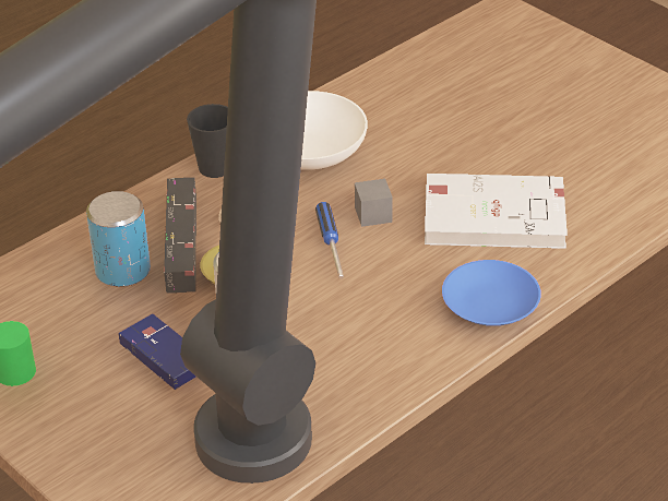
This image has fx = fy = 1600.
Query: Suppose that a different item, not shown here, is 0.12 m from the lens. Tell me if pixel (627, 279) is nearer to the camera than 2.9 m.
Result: no
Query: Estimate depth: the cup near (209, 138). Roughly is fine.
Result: 2.3 m
